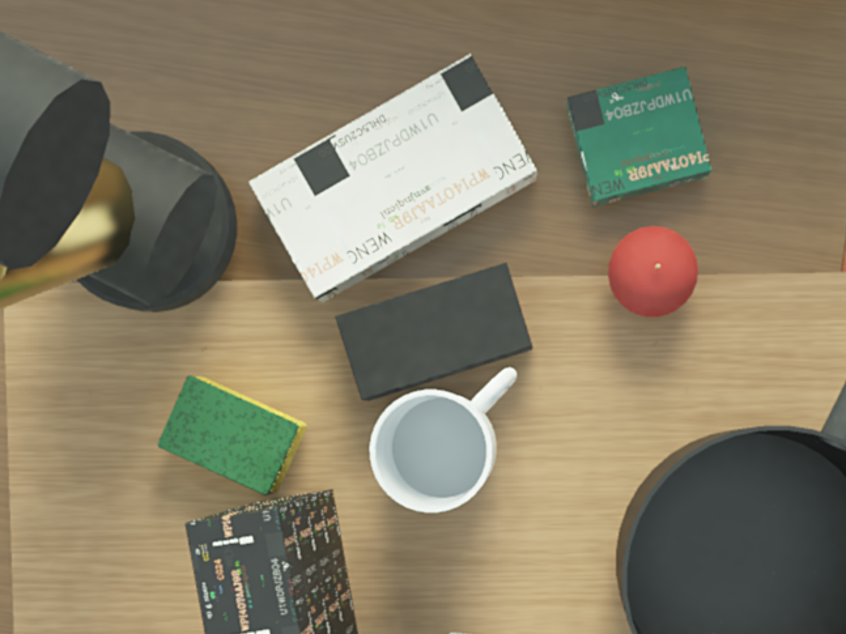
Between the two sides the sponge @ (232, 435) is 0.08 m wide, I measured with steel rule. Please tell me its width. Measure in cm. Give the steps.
Real span ≈ 8.0 cm (given)
There's nothing to calculate: the width is 8.0 cm.
